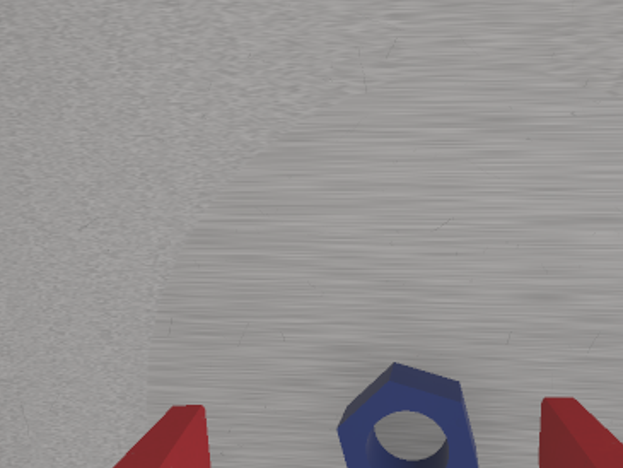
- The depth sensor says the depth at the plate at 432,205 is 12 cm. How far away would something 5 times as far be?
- 60 cm
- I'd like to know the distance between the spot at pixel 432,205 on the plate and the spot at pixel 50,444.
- 10.1 cm
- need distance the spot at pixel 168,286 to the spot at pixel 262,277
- 2.2 cm
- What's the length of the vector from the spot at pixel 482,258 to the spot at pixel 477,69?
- 3.8 cm
